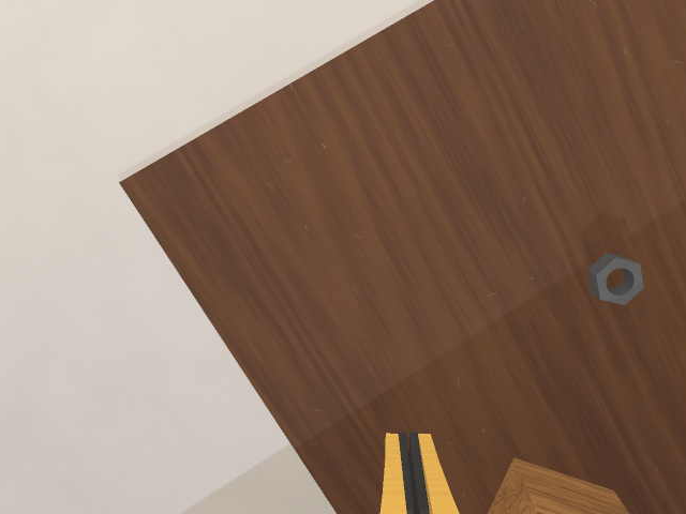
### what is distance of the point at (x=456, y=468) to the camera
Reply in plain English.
It's 26.6 cm away.

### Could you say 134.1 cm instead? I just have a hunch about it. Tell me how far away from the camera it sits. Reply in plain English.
26.6 cm or so.

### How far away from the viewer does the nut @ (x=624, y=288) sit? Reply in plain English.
Depth: 23.7 cm.

